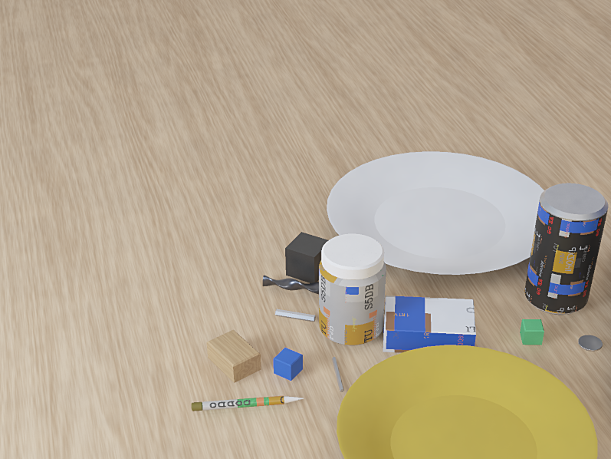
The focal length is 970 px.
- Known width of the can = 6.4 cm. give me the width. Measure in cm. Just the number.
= 6.4
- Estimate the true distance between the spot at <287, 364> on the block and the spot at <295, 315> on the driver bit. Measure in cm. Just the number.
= 9.3
